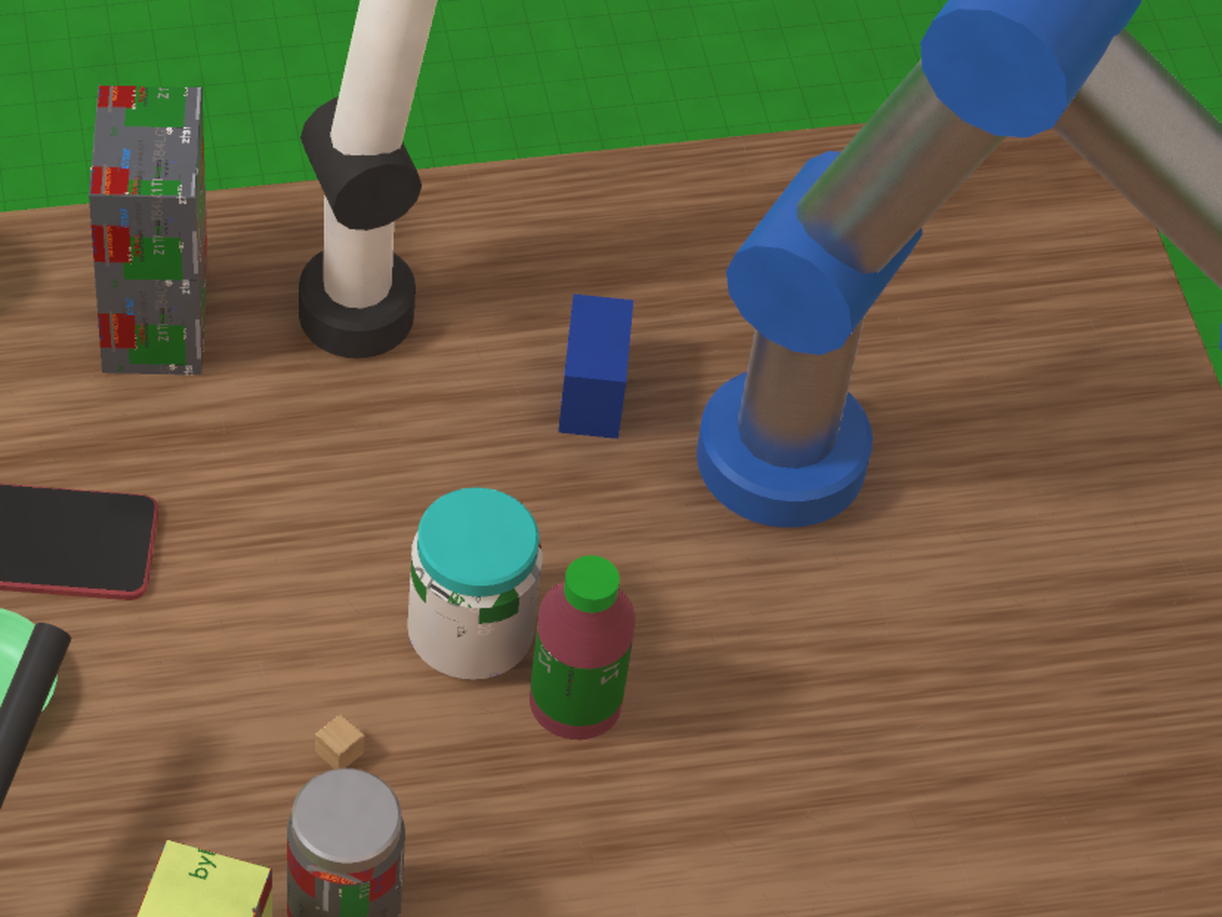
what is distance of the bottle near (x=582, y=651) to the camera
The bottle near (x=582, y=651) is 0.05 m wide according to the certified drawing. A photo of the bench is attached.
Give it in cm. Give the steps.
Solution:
True size ≈ 5.0 cm, as given
Edge pixels: (536, 641), (629, 653)
Size in the image = √((629 − 536)² + (653 − 641)²) = 94 px
Focal length ≈ 3160 px
Depth = focal length × true size / size in the image = 3160 × 5.0 / 94 = 168.1 cm
